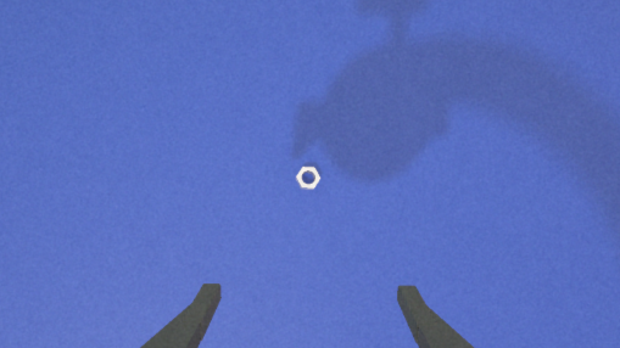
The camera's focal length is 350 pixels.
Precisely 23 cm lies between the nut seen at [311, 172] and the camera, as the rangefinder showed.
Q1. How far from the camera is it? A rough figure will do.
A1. 23 cm

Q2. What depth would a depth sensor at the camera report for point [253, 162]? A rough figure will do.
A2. 23 cm

